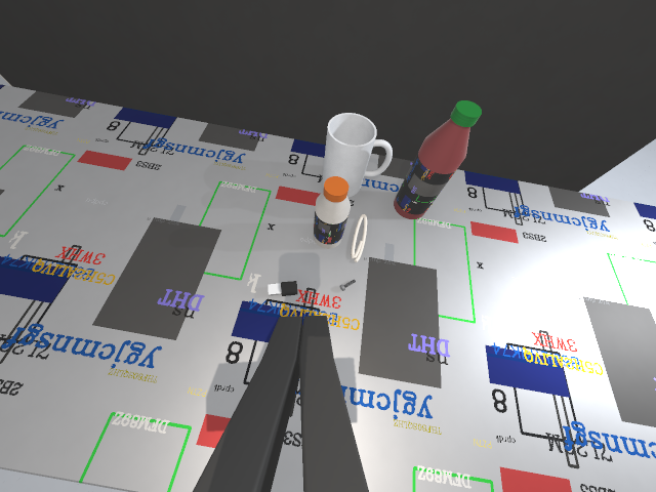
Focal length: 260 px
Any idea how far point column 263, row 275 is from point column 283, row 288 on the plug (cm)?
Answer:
4.1 cm
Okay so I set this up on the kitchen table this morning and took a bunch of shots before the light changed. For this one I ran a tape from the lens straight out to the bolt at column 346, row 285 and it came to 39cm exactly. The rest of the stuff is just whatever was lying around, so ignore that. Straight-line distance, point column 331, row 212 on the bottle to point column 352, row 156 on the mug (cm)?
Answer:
10.6 cm
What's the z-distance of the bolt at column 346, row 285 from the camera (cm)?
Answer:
39 cm
